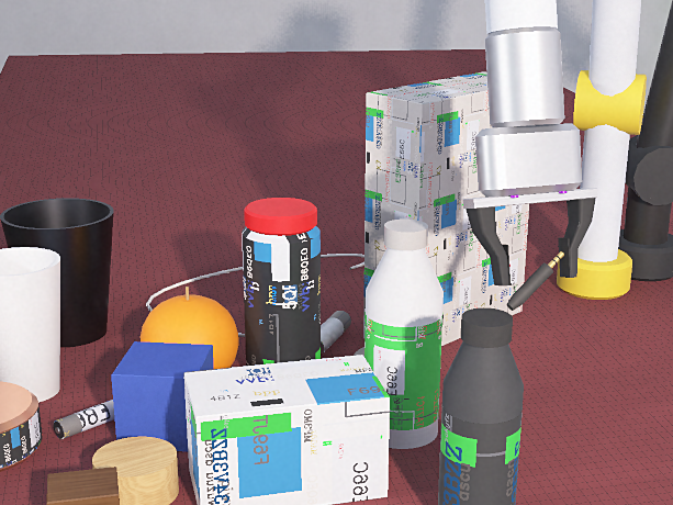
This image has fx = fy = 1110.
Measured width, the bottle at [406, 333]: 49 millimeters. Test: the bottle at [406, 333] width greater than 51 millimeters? No.
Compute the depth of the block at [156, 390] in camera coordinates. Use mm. 712 millimeters.
